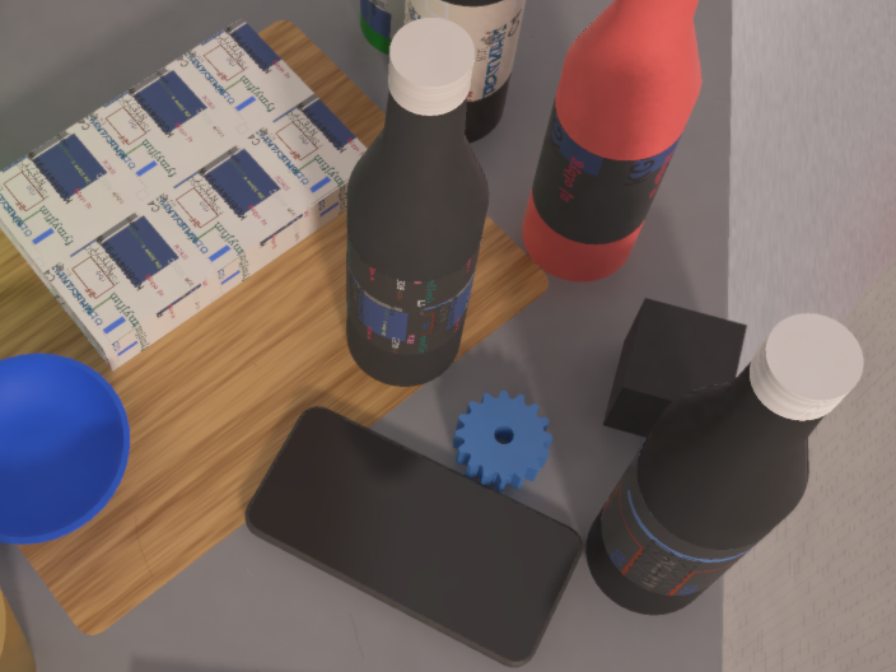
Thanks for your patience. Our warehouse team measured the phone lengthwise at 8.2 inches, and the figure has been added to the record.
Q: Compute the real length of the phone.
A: 8.2 inches
